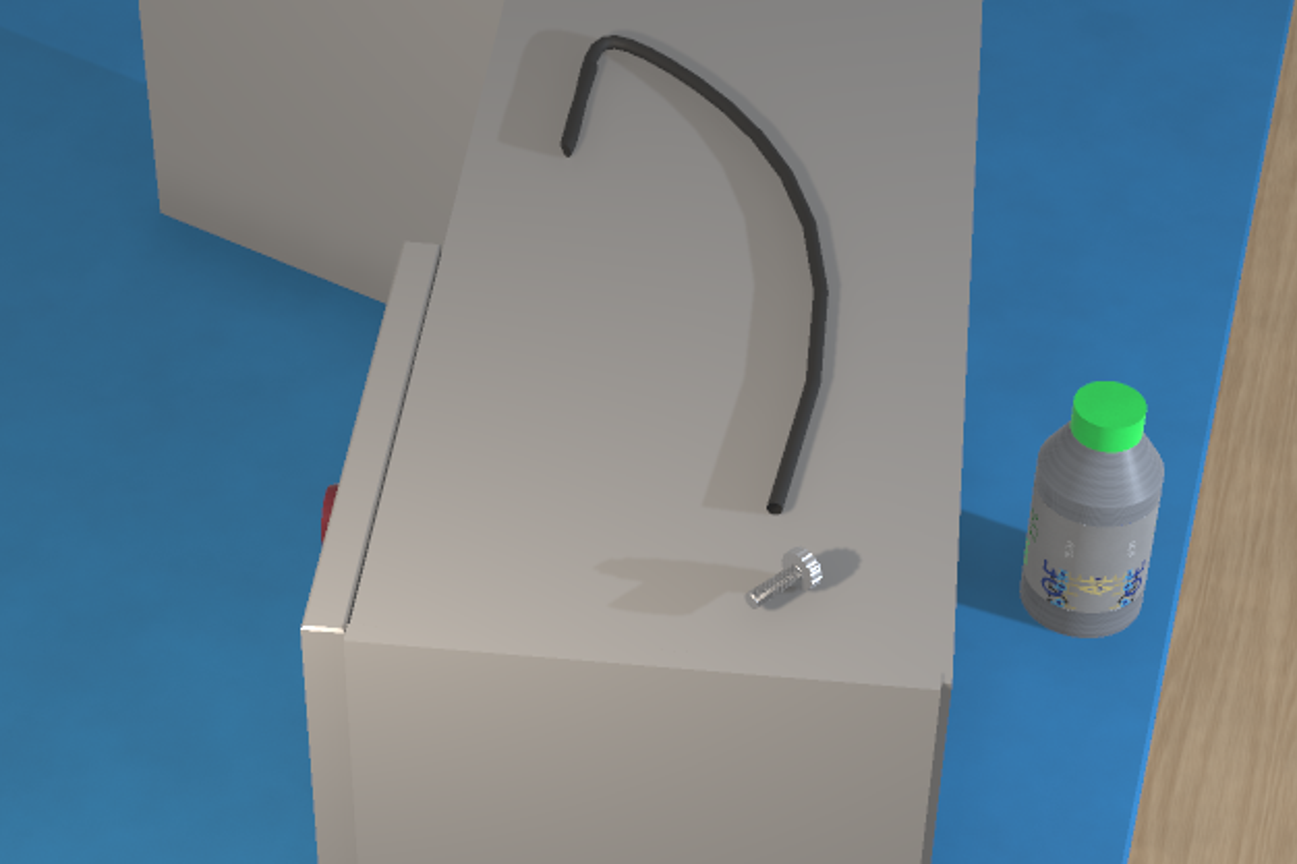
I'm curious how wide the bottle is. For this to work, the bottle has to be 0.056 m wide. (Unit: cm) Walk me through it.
Depth ≈ 131.1 cm
Edges: (1033, 500), (1154, 518)
Size in the image = √((1154 − 1033)² + (518 − 500)²) = 122 px
Focal length ≈ 3170 px
Real size = depth × size in the image ÷ focal length = 131.1 × 122 ÷ 3170 = 5.0 cm
